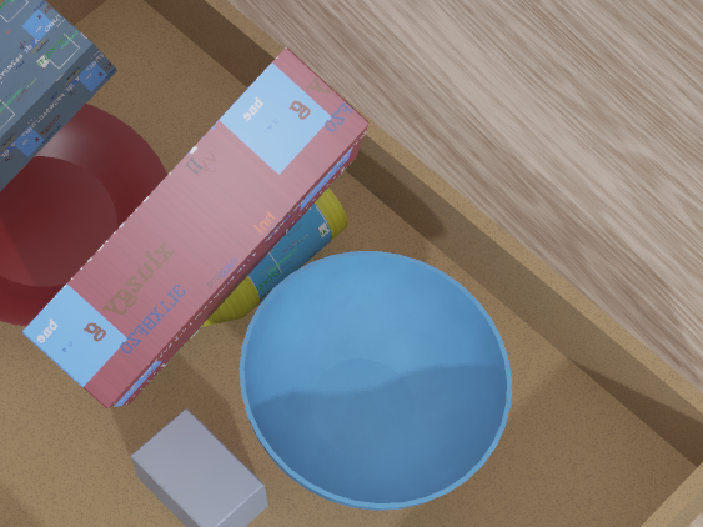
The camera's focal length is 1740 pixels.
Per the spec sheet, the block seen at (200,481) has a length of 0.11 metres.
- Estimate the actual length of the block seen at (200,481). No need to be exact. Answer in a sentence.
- The span of the block seen at (200,481) along its longest direction is 0.11 metres.
